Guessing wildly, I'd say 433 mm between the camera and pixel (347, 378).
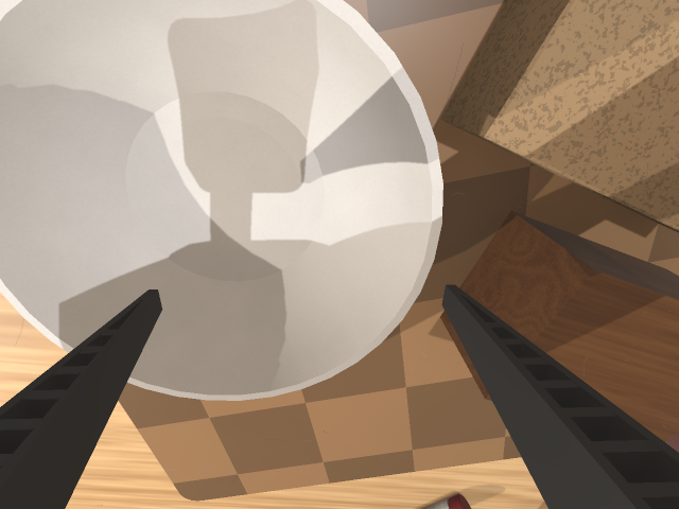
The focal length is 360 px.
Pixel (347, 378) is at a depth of 187 mm.
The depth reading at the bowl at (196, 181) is 127 mm.
